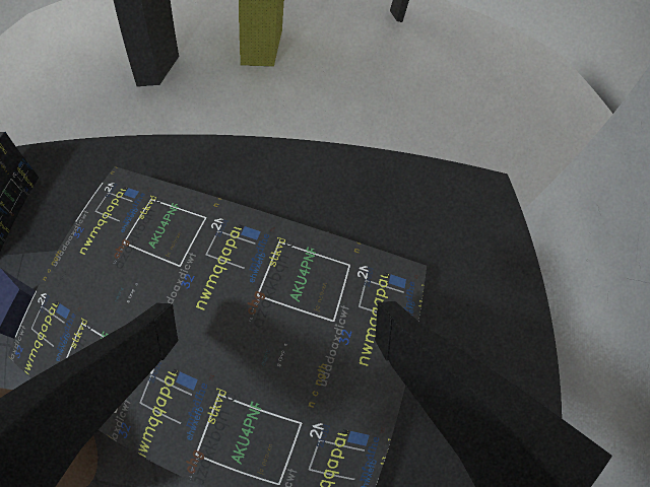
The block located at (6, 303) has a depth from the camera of 11.5 cm.
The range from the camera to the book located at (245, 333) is 15.3 cm.
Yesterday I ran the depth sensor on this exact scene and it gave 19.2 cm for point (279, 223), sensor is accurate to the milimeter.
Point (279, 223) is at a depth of 19.2 cm.
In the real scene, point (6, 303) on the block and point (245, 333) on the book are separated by 17 cm, point to point.
